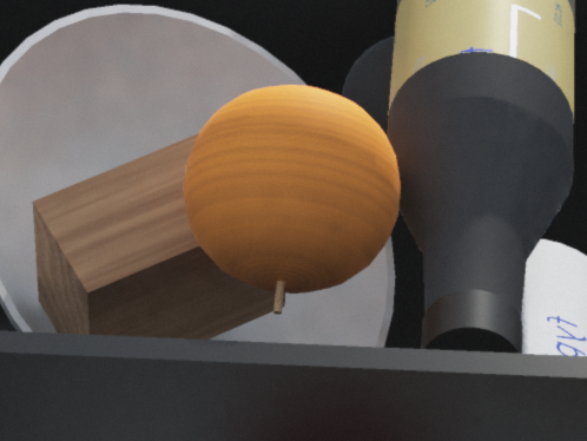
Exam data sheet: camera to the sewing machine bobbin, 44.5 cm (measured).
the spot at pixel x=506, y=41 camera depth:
98.4 cm.
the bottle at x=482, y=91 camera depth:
96.3 cm.
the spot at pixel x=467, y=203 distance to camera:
94.1 cm.
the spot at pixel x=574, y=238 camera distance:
112.9 cm.
